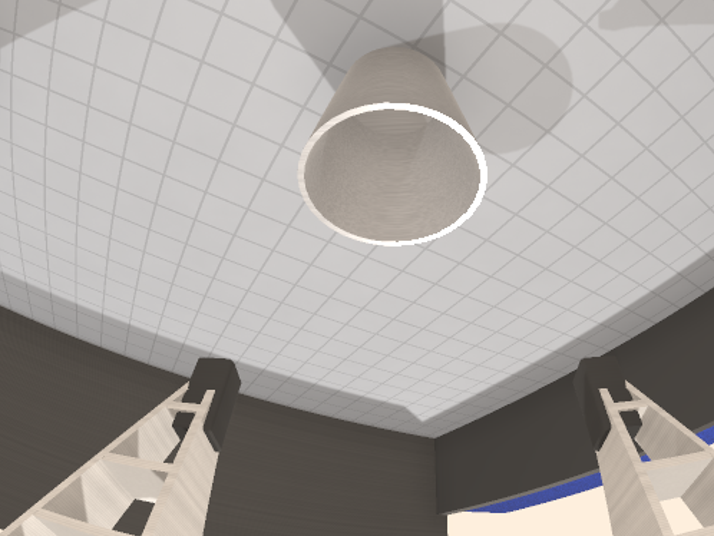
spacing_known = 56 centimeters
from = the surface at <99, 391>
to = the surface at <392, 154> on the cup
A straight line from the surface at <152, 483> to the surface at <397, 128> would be 27.5 centimeters long.
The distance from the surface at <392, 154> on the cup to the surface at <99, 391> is 56 centimeters.
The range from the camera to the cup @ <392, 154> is 31.2 centimeters.
